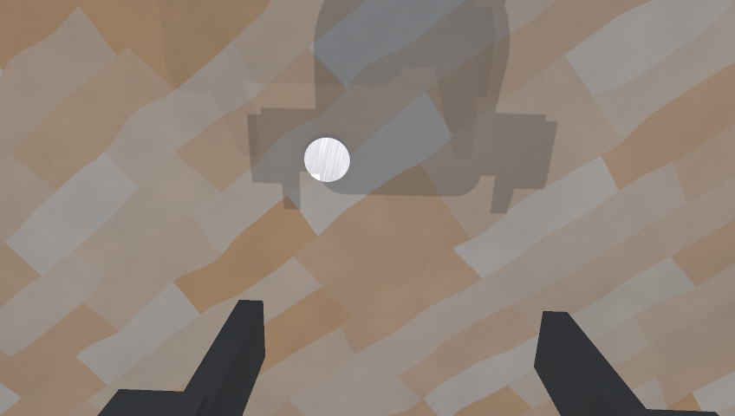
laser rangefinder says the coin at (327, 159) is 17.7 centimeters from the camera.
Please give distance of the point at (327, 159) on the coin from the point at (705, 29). 14.9 centimeters
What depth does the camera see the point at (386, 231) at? 19.1 centimeters
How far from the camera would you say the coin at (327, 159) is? 17.7 centimeters
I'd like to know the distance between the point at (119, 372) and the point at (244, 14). 18 centimeters
